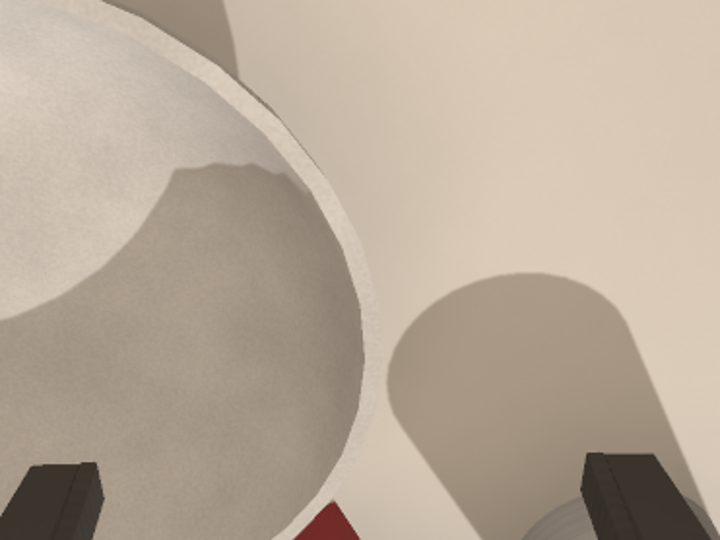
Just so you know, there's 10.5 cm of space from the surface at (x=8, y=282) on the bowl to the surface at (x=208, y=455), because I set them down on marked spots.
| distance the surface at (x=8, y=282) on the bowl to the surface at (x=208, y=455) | 10.5 cm |
